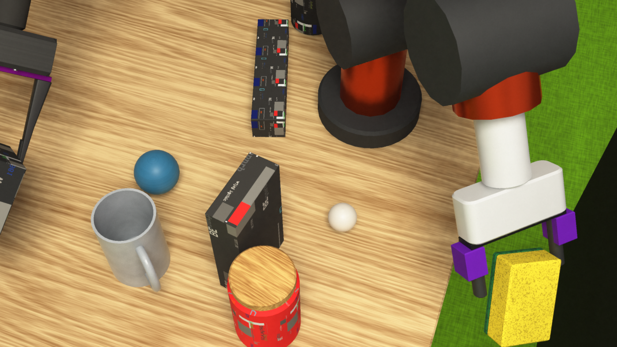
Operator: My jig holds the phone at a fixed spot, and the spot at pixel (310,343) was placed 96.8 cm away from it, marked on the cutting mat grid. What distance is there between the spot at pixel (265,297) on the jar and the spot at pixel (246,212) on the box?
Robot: 9.5 cm
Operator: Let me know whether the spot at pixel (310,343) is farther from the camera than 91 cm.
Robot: yes
